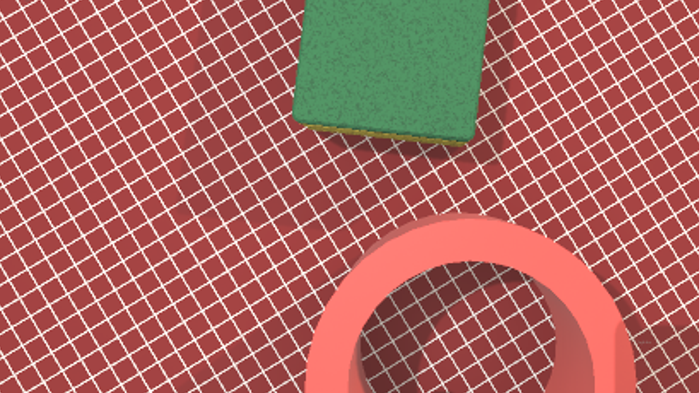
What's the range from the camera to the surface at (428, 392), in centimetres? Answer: Approx. 23 centimetres.
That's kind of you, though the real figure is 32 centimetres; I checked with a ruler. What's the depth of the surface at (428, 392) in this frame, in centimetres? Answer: 32 centimetres.
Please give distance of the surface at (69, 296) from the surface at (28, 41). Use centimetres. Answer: Approx. 13.9 centimetres.
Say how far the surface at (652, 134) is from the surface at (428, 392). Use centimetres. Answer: Approx. 18.7 centimetres.
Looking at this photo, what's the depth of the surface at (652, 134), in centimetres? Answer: Approx. 30.5 centimetres.
